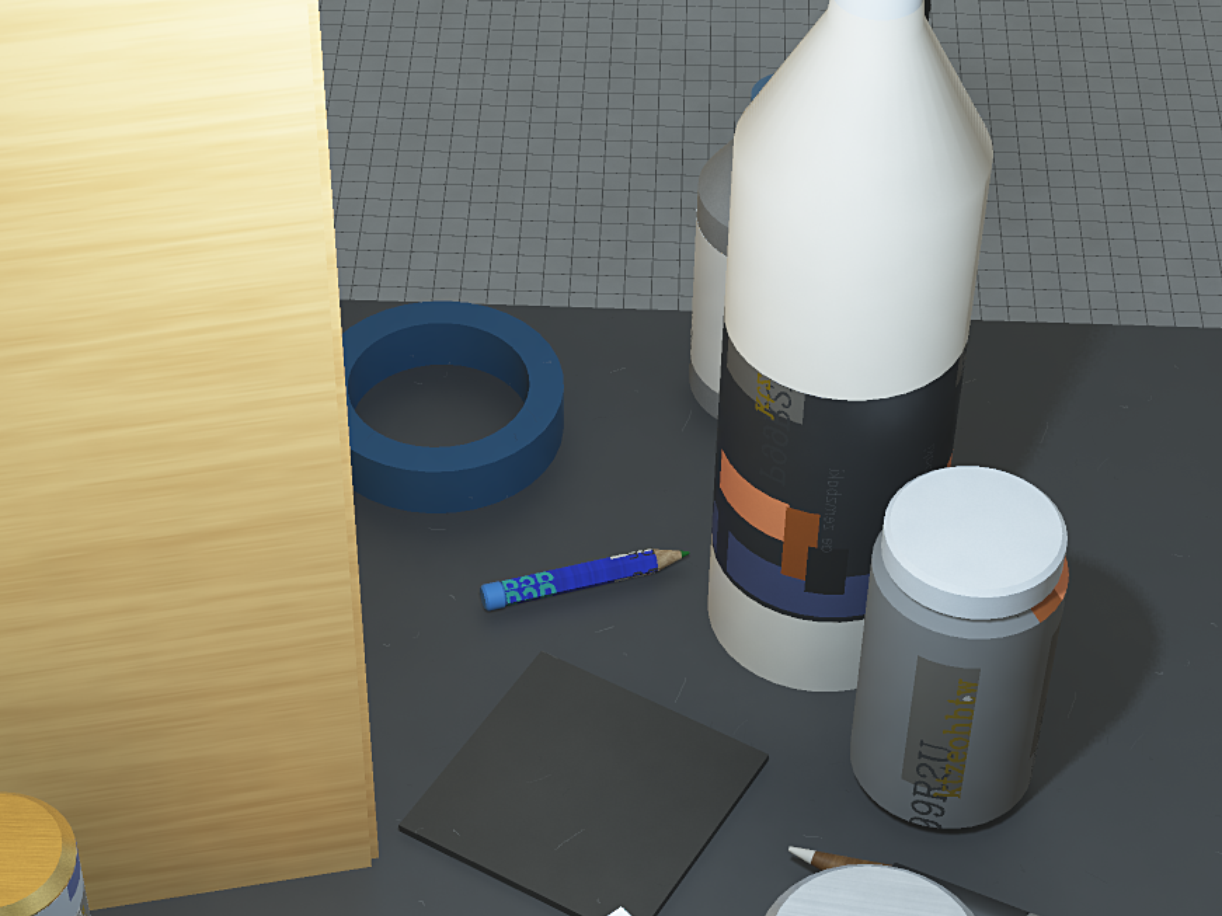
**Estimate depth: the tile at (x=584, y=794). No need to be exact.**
107 centimetres from the camera.

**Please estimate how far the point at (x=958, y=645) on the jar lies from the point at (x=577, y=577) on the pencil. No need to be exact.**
Just about 20 centimetres.

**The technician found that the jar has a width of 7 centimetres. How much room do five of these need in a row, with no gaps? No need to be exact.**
Going by the figure you gave, it's 35 centimetres.

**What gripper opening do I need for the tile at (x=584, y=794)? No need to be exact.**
11 centimetres

